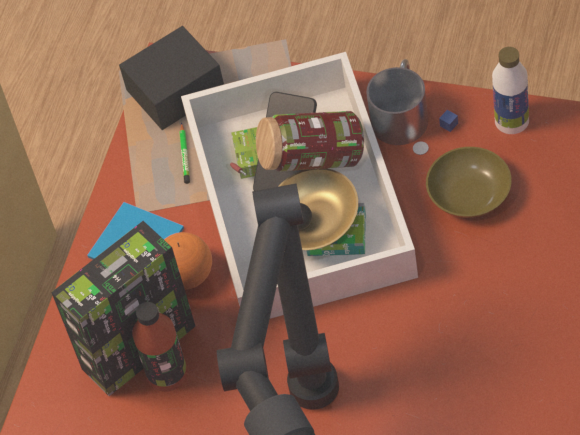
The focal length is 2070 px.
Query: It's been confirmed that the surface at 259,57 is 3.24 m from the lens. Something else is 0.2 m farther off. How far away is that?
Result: 3.44 m
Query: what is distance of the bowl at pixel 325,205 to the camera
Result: 3.01 m
